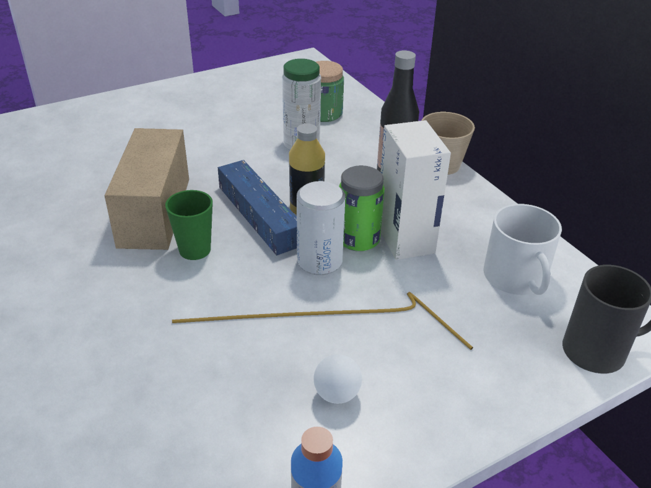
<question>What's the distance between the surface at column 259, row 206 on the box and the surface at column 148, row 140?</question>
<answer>Around 0.206 m</answer>
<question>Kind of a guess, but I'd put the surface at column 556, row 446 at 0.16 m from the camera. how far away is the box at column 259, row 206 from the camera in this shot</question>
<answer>Around 1.068 m</answer>
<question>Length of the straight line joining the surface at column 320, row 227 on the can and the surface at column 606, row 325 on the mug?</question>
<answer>Around 0.379 m</answer>
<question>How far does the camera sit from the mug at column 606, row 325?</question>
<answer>Around 0.83 m</answer>
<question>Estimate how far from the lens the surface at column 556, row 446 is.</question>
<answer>Around 1.712 m</answer>
